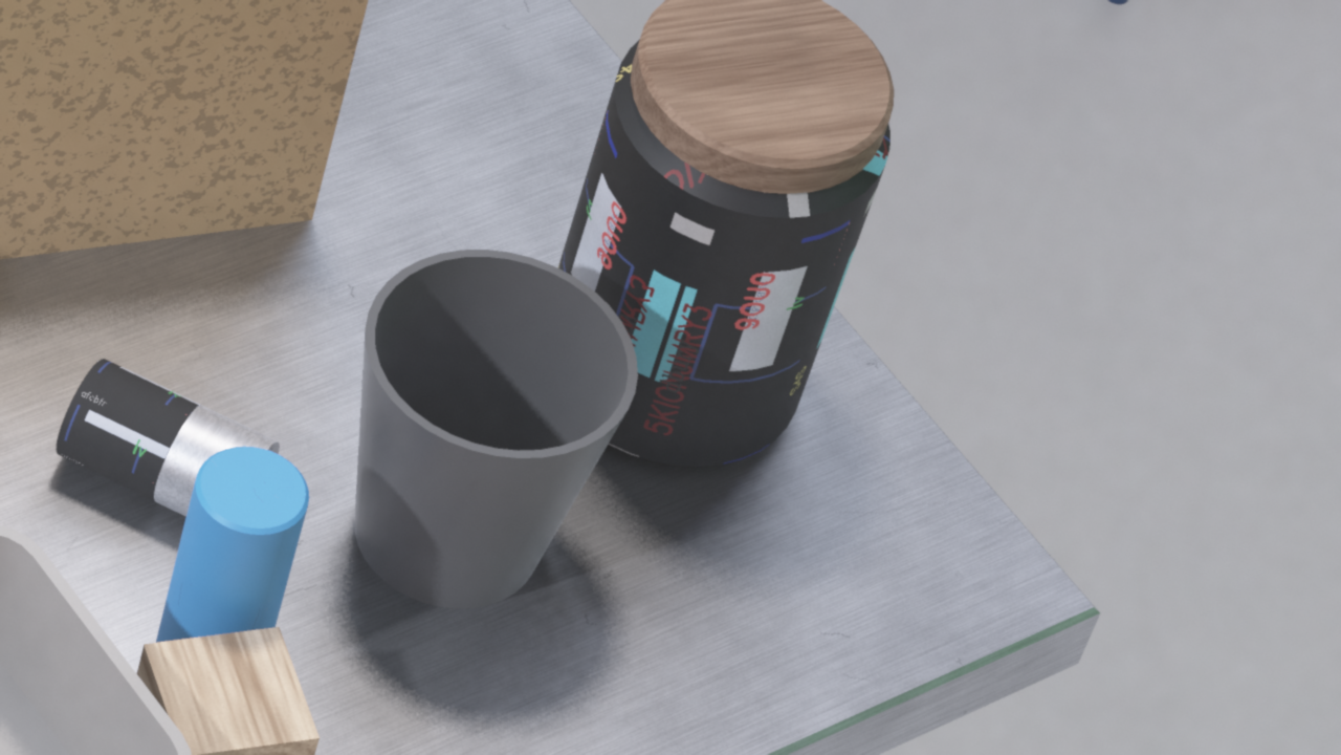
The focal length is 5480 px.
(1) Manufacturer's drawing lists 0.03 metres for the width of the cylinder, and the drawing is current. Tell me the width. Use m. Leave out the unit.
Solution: 0.03
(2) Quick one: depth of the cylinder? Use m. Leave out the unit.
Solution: 1.44
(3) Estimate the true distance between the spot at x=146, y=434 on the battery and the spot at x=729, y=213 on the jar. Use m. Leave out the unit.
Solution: 0.17
